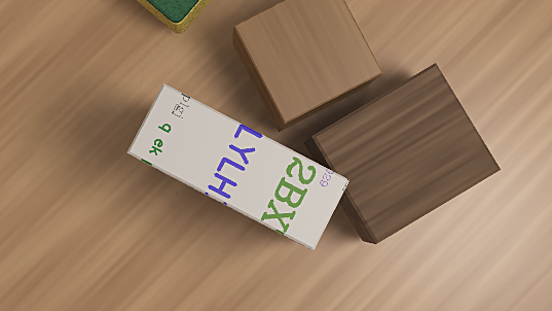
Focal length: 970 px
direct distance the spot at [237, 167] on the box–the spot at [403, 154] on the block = 3.2 inches
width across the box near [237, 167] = 1.1 inches
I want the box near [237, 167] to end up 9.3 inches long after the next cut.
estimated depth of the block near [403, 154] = 15.3 inches
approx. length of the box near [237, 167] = 2.9 inches
